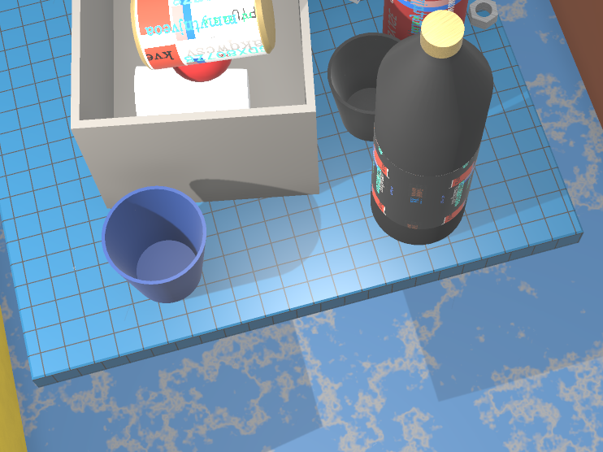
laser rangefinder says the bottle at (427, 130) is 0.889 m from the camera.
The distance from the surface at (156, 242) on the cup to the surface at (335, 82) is 0.214 m.
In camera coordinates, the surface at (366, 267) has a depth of 1.093 m.
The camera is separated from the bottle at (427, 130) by 0.889 m.
